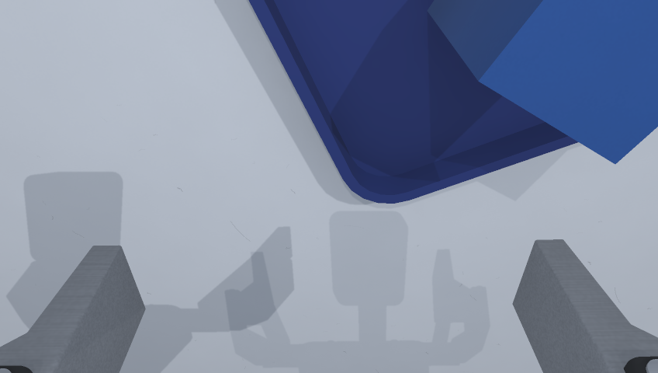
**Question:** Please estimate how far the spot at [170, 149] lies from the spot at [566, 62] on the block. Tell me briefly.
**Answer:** 6.4 inches or so.

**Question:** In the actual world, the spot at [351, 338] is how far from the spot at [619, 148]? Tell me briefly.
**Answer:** 8.2 inches

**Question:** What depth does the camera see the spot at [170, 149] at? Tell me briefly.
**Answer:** Roughly 7.9 inches.

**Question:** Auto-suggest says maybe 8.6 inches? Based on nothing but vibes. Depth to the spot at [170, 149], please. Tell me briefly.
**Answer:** 7.9 inches from the camera.

